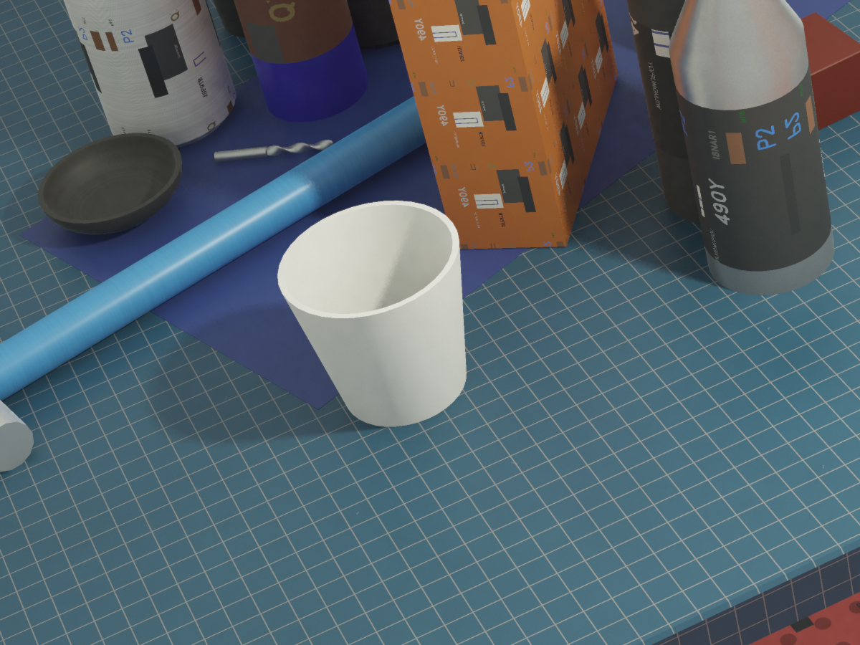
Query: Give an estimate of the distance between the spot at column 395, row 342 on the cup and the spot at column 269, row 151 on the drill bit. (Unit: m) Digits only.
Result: 0.272
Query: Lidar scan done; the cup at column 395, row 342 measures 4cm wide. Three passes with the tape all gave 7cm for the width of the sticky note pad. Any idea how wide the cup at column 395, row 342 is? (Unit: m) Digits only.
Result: 0.04
